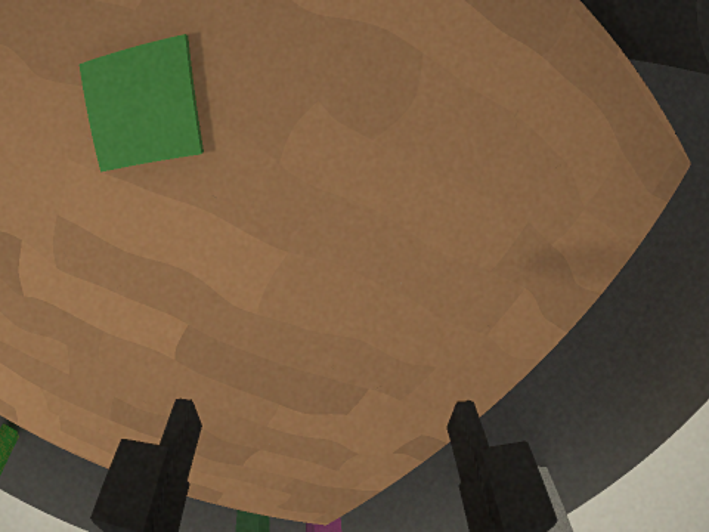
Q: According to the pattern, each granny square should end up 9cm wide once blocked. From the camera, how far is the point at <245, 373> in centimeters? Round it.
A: 28
